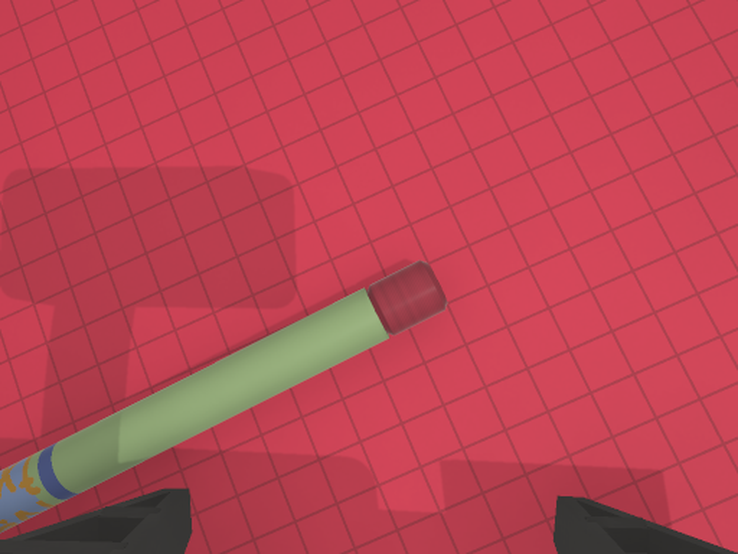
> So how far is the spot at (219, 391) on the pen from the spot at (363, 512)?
34 millimetres.
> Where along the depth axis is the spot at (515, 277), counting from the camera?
103 millimetres.
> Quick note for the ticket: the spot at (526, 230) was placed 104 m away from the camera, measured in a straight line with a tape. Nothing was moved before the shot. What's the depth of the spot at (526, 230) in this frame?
I think there's been a mix-up: it looks like 104 millimetres, not 104 m.
